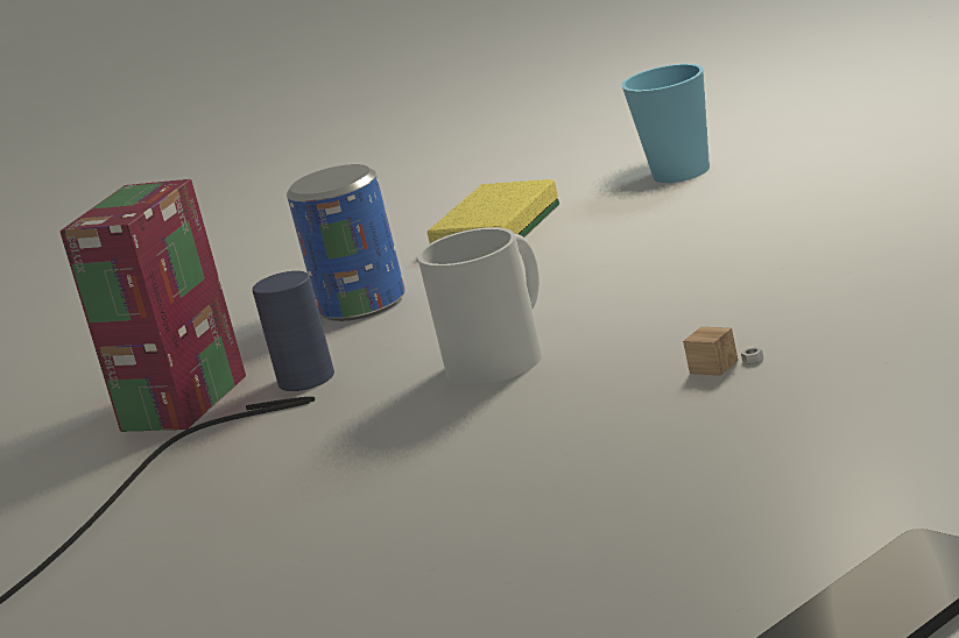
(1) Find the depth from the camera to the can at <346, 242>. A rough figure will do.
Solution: About 1.9 m from the camera.
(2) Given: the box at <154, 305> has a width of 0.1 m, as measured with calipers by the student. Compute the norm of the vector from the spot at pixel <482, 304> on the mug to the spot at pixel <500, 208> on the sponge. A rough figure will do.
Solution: 0.3 m
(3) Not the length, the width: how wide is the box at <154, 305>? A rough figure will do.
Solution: 0.1 m wide.
